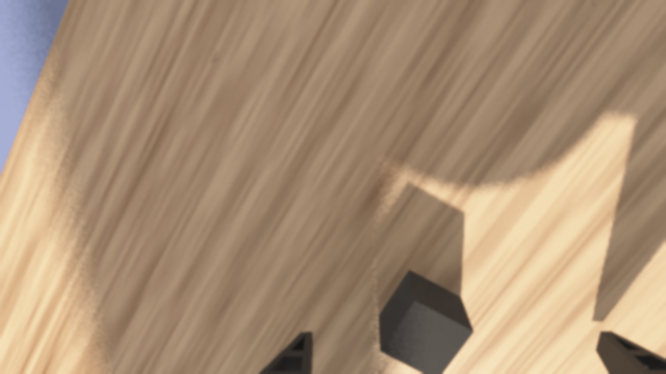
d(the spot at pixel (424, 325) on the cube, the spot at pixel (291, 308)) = 0.046 m
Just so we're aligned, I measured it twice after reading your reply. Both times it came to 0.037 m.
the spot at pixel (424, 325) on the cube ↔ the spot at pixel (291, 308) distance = 0.037 m
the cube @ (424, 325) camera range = 0.112 m
